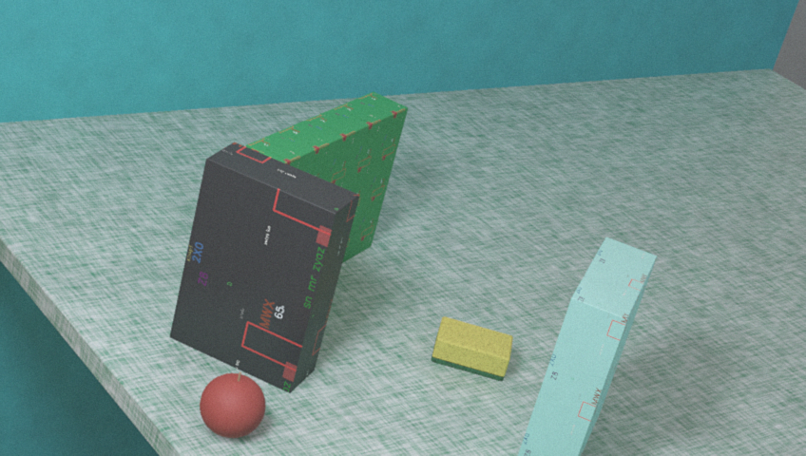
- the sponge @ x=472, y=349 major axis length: 0.3 feet.
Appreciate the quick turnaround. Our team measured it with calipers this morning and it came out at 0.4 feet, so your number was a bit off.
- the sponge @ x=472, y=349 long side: 0.4 feet.
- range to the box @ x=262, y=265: 7.4 feet.
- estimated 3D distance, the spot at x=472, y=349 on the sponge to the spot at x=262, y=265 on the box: 1.3 feet.
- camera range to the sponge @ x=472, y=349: 8.1 feet.
